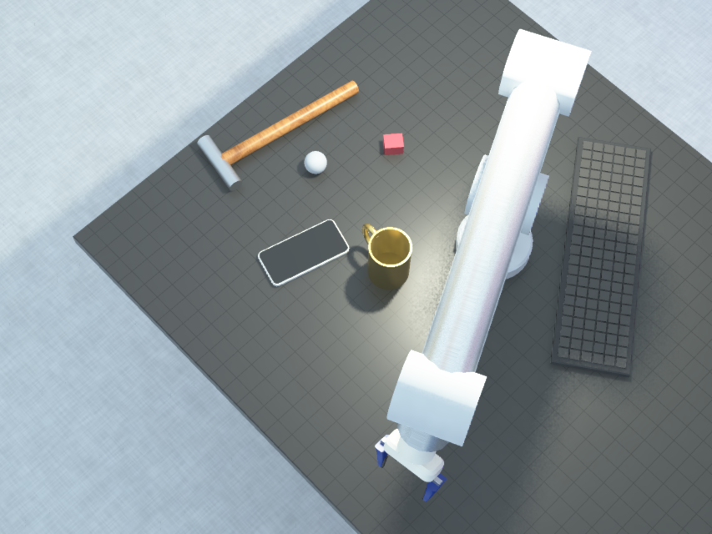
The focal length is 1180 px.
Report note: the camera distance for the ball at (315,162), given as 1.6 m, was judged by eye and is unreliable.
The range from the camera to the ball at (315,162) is 2.06 m.
